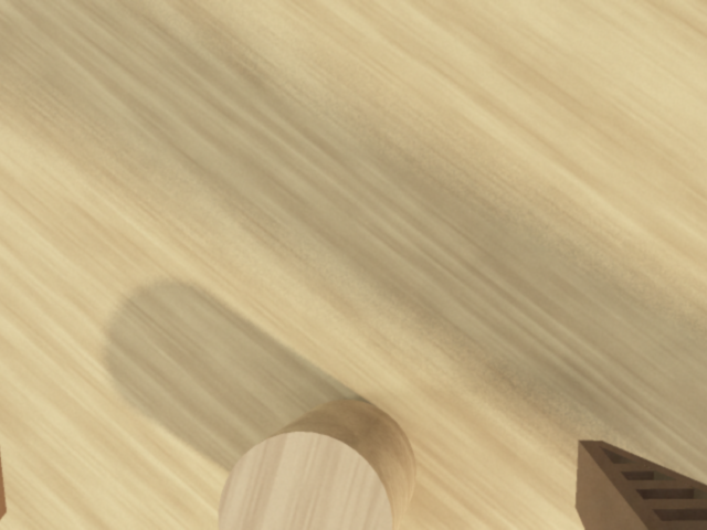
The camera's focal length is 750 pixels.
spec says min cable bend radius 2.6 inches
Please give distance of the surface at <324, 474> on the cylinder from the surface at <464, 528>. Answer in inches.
Approximately 2.9 inches.

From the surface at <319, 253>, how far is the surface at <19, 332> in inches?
Somewhere around 4.6 inches.

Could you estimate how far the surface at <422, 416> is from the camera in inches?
9.8 inches.

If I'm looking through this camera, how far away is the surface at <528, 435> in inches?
Roughly 9.6 inches.

